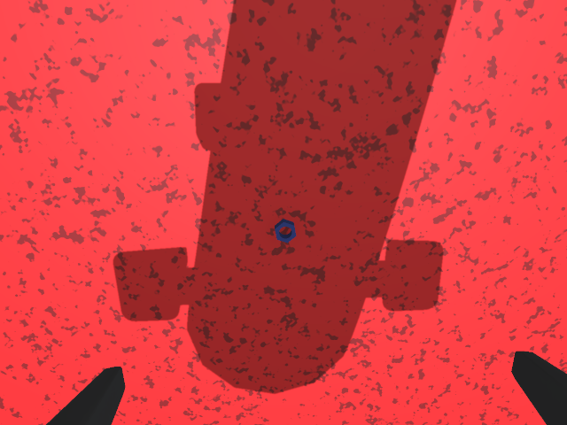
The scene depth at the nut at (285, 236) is 7.9 in.
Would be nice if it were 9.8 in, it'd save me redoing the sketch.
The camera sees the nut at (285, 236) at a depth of 7.9 in.
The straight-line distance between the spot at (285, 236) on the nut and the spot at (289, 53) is 3.3 in.
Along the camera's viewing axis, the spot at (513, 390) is 9.4 in out.
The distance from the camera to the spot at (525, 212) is 8 in.
